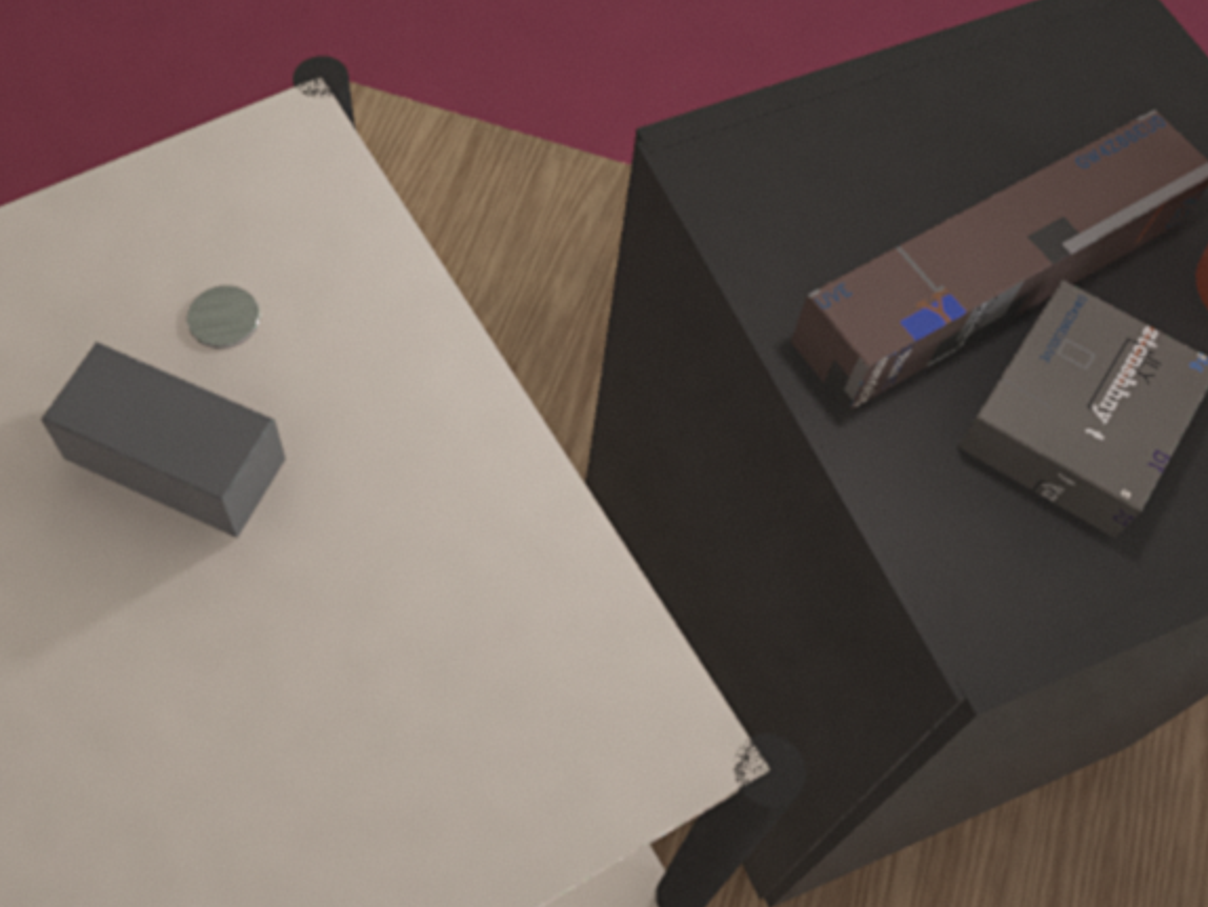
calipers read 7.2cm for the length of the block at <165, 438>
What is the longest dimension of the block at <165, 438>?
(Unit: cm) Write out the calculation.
Actual size = 7.2 cm (your figure)
Answer: 7.2 cm
